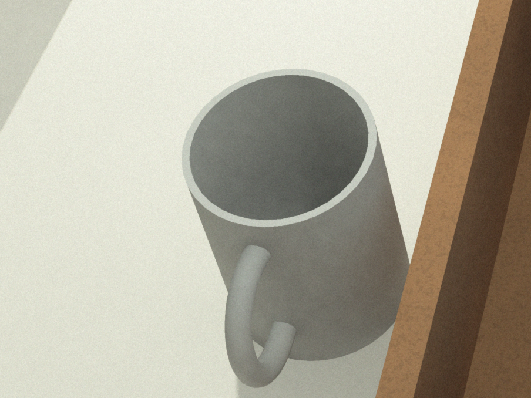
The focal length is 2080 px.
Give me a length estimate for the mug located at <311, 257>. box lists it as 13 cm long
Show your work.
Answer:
Physical size ≈ 13.0 cm, as given
No estimate is needed, so the answer is 13.0 cm.
